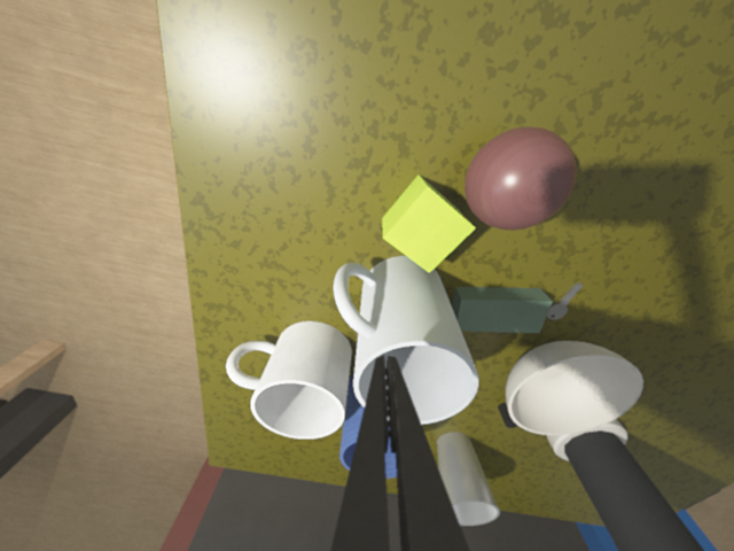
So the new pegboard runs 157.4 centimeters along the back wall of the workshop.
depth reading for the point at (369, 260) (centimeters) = 25.9
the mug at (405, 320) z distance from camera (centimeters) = 17.4
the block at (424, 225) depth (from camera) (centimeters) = 19.2
